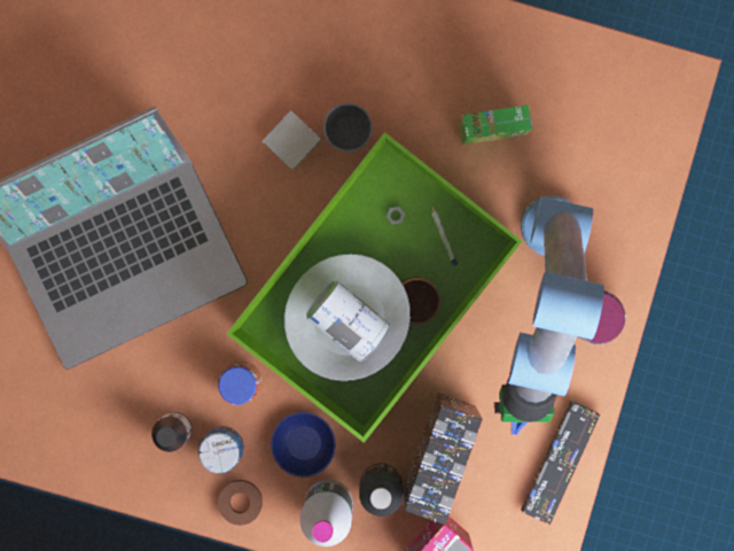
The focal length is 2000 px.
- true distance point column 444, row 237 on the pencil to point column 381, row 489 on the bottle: 0.42 m
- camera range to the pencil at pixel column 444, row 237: 3.11 m
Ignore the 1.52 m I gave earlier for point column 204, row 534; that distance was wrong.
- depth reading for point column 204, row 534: 3.14 m
